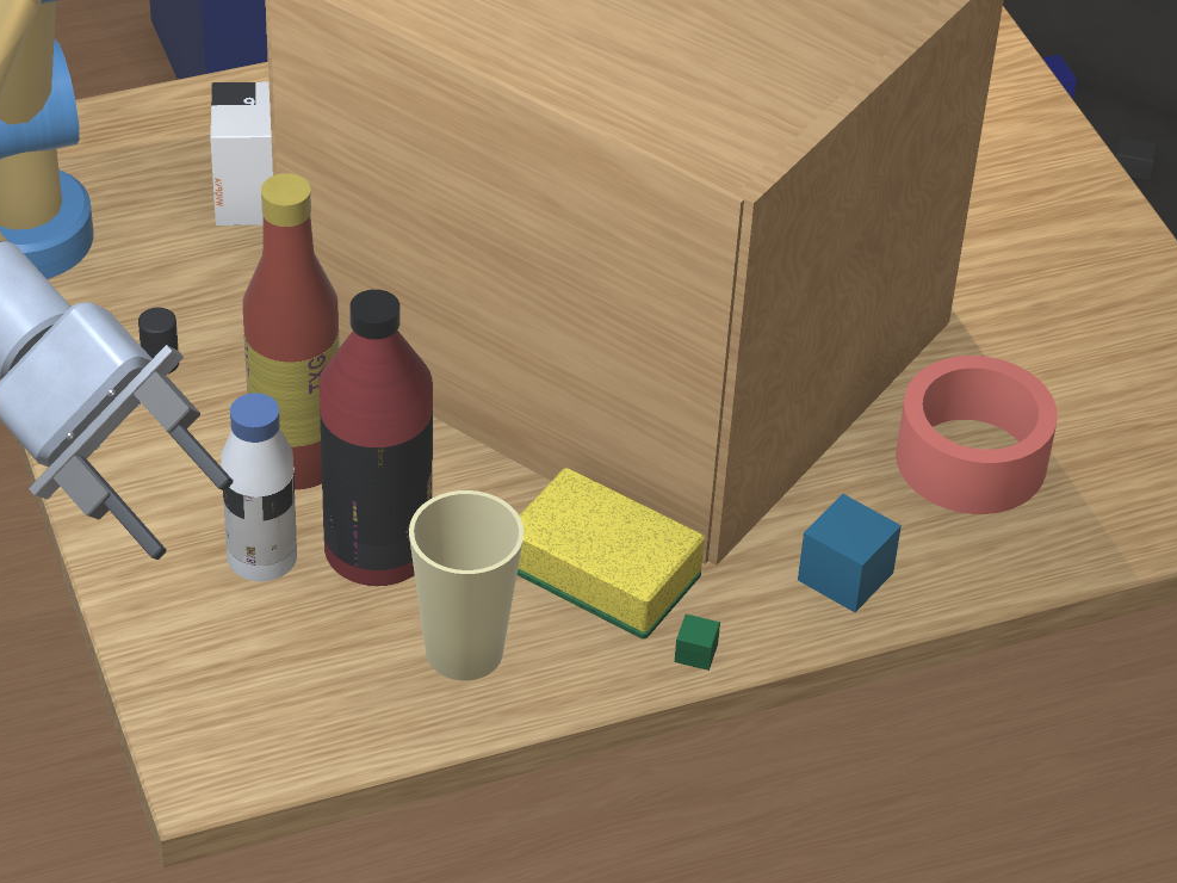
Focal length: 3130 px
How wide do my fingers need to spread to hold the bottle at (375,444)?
around 7 centimeters
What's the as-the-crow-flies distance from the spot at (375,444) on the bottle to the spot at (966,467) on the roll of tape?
around 39 centimeters
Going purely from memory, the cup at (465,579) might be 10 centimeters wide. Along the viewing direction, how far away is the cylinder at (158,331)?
around 209 centimeters
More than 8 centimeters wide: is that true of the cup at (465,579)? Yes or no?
no
